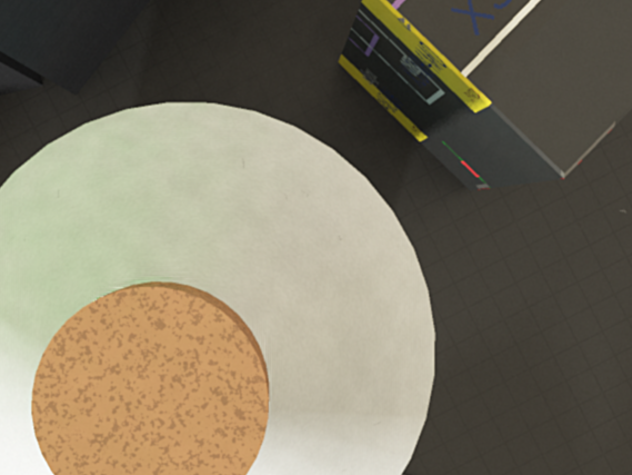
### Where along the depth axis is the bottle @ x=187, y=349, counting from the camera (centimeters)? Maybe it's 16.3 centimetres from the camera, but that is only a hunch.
roughly 19.3cm

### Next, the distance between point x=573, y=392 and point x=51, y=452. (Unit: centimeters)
roughly 33.7cm

